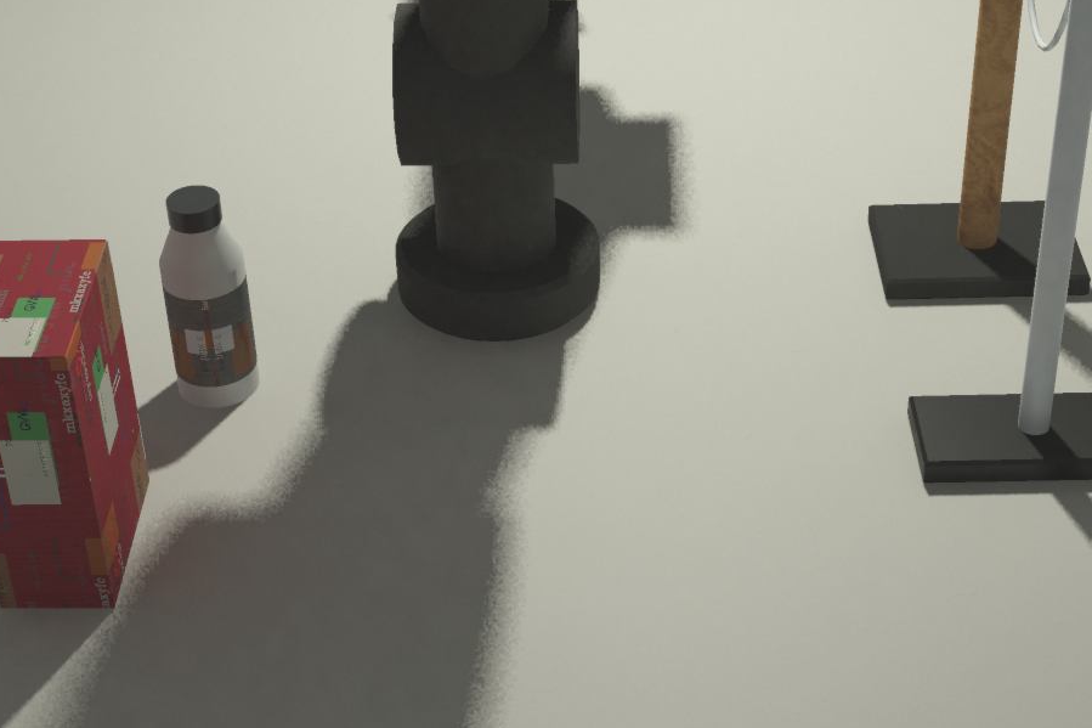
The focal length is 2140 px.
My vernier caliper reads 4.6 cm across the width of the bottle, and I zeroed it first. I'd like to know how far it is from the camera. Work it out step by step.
Actual span = 4.6 cm (as stated)
Edge pixels: (165, 302), (247, 290)
Span in pixels = sqrt((247 - 165)**2 + (302 - 290)**2) = 83 px
Distance from the camera = focal length * actual span / span in pixels = 2140 * 4.6 / 83 = 118.6 cm
